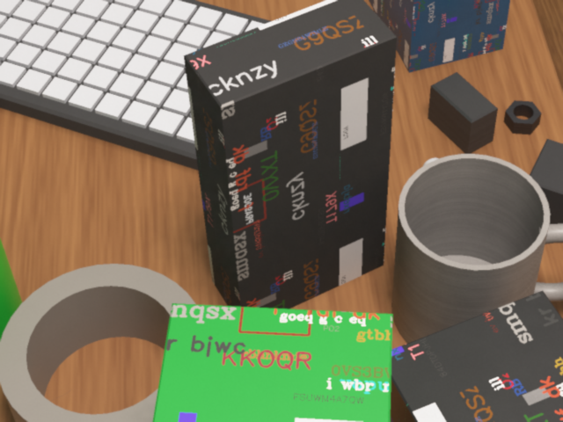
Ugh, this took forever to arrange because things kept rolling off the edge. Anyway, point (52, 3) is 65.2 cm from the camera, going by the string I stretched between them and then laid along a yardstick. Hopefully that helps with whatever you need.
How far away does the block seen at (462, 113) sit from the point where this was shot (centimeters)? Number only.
57.6
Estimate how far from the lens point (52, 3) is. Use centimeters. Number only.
65.2
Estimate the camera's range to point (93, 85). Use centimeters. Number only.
61.2
